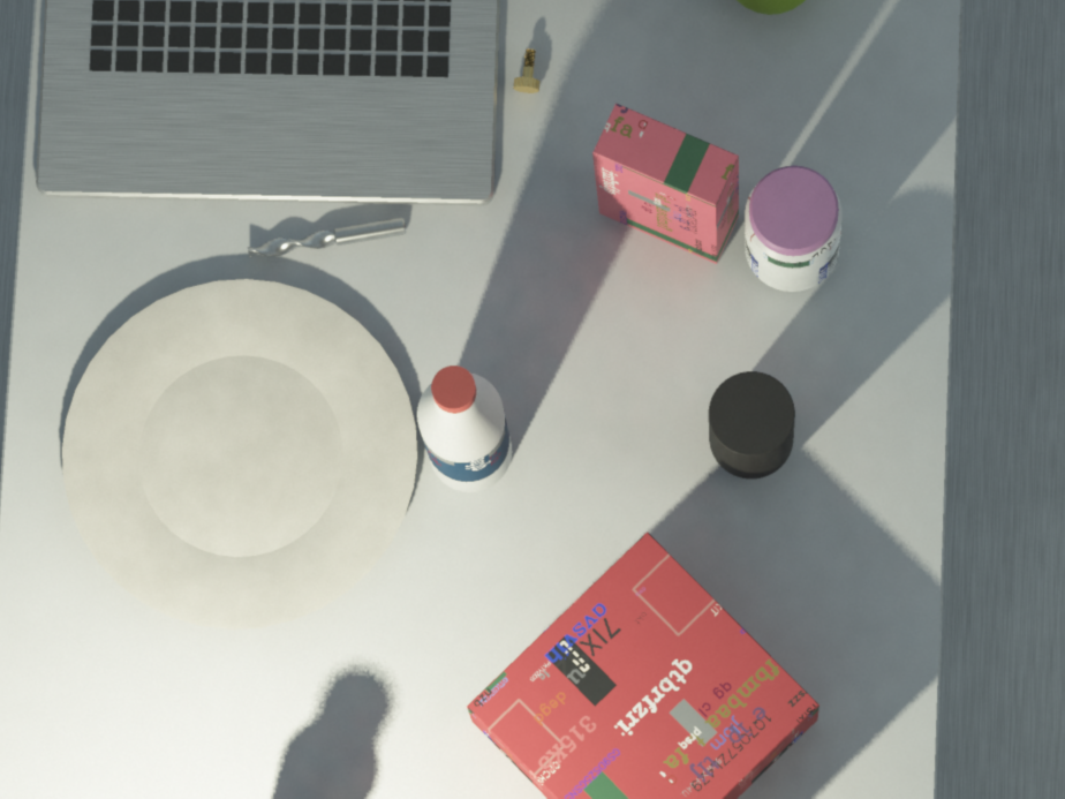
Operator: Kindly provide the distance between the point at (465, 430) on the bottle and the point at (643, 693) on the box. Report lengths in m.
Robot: 0.23
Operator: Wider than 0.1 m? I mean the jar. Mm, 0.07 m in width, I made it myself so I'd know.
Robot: nope
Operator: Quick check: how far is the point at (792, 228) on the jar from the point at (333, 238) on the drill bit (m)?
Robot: 0.36
